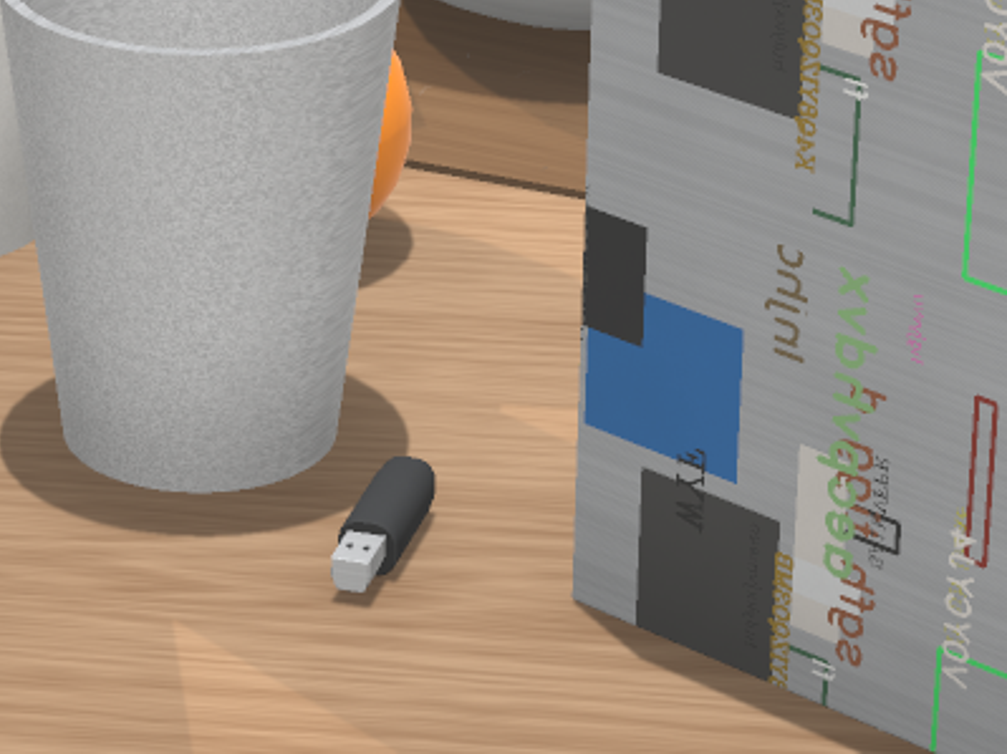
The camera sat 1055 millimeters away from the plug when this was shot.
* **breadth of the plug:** 13 millimeters.
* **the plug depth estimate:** 1055 millimeters.
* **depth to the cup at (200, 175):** 1053 millimeters.
